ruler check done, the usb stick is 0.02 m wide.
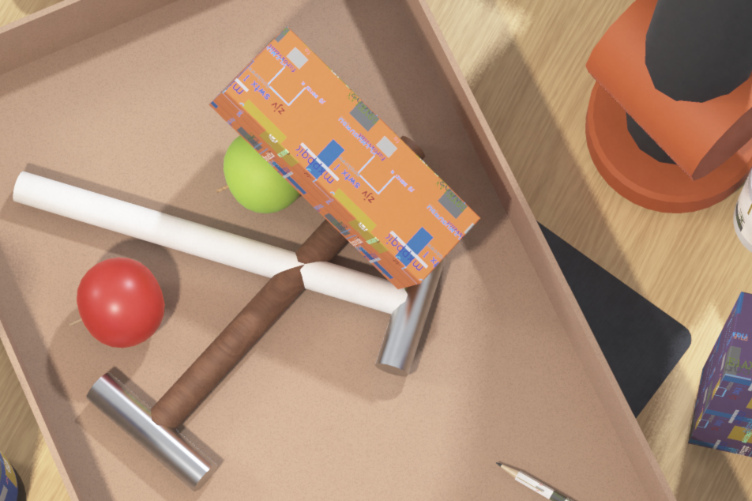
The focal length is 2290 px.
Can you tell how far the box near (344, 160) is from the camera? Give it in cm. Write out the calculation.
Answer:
Actual size ≈ 20.2 cm
Endpoints: (247, 64), (444, 257)
Size in pixels = √((444 − 247)² + (257 − 64)²) = 276 px
Depth = focal length × actual size / size in pixels = 2290 × 20.2 / 276 = 167.6 cm
